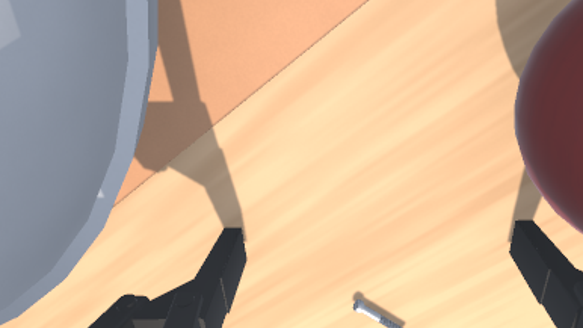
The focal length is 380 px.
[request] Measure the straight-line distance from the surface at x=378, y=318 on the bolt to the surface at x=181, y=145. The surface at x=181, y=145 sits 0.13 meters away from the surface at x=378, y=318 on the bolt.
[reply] 0.13 meters
